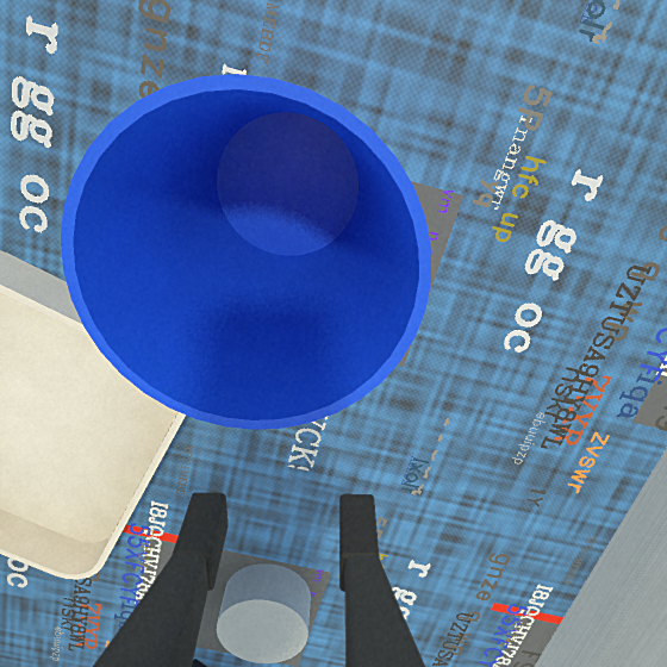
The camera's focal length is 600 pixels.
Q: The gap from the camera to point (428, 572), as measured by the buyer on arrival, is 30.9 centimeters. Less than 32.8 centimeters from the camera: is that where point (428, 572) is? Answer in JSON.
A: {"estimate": true}
